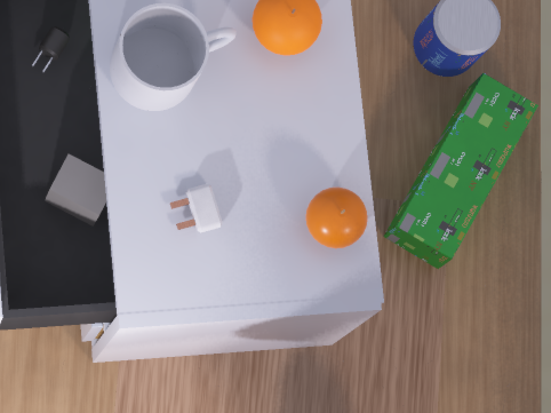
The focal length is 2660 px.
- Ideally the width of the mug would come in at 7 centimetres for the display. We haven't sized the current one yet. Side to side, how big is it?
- About 9 centimetres.
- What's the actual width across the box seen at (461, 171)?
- About 7 centimetres.
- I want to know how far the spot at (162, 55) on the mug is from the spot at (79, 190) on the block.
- About 16 centimetres.
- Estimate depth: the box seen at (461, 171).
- About 289 centimetres.
